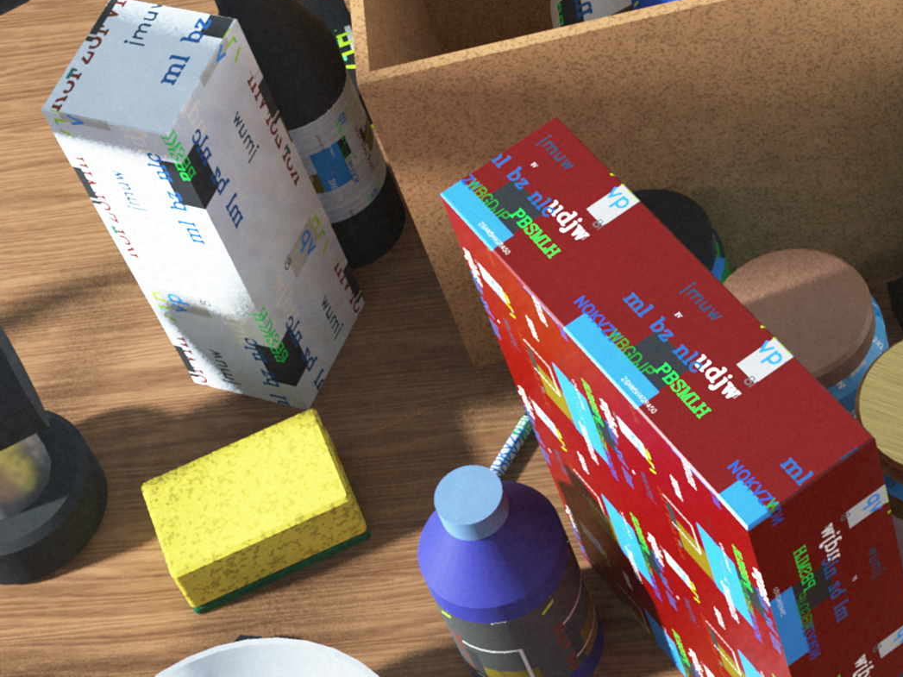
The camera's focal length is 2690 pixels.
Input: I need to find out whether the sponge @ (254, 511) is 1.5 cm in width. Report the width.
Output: I'd estimate 9.5 cm.
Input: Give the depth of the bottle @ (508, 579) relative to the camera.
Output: The bottle @ (508, 579) sits about 115.8 cm away.
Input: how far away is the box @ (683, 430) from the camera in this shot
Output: Around 96.2 cm.
